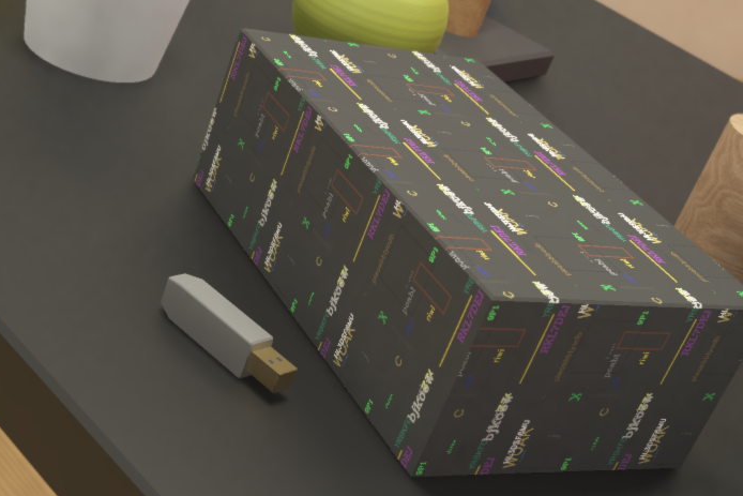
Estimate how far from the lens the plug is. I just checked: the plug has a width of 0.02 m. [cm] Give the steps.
Actual size = 2.0 cm (as stated)
Edges: (211, 353), (244, 314)
Size in pixels = √((244 - 211)² + (353 - 314)²) = 51 px
Focal length ≈ 1420 px
Depth = focal length × actual size / size in pixels = 1420 × 2.0 / 51 = 55.7 cm
